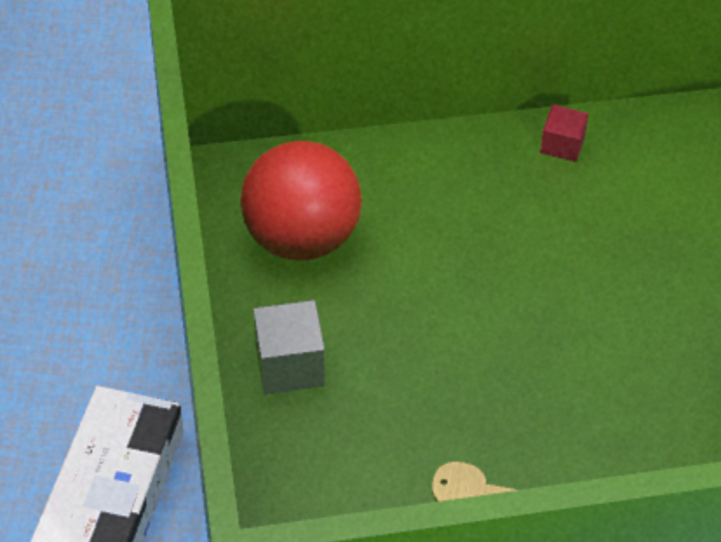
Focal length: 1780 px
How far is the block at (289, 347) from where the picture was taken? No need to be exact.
97cm
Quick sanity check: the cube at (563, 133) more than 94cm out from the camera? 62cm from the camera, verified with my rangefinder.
Nope
